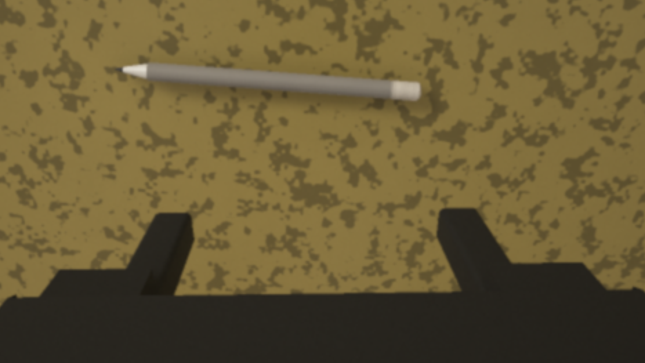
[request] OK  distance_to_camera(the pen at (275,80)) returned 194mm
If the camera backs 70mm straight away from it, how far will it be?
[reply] 264mm
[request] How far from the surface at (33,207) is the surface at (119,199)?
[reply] 44mm
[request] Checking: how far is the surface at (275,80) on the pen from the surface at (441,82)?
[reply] 70mm
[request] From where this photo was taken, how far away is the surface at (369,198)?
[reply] 229mm
